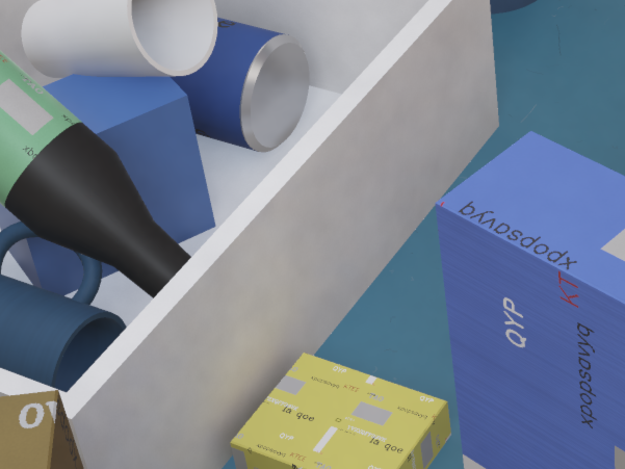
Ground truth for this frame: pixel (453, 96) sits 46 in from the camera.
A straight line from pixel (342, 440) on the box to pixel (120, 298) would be 8.8 in long.
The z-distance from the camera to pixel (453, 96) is 46 in.
